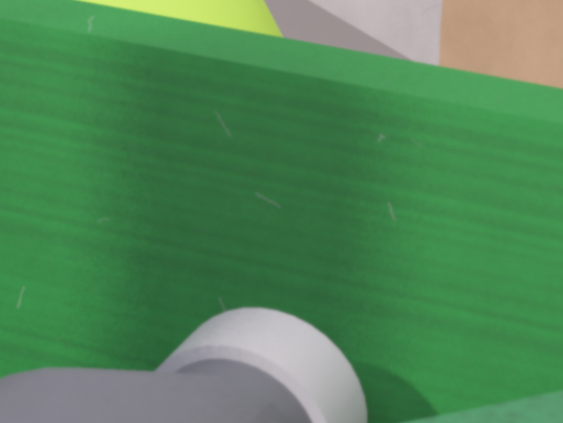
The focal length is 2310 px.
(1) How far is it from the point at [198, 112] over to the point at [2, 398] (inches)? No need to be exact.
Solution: 3 in
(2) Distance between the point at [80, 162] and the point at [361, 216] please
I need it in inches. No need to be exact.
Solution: 2 in
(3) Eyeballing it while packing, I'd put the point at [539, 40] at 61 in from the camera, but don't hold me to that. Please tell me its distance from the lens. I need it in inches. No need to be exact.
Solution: 32 in
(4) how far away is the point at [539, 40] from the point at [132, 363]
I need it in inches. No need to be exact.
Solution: 18 in
